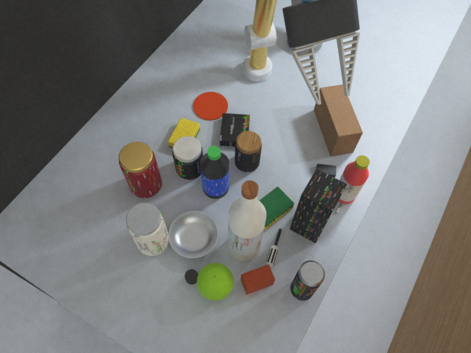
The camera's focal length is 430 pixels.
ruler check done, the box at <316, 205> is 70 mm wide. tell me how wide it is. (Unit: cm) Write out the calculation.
Actual span ≈ 7.0 cm (as stated)
There's nothing to calculate: the width is 7.0 cm.
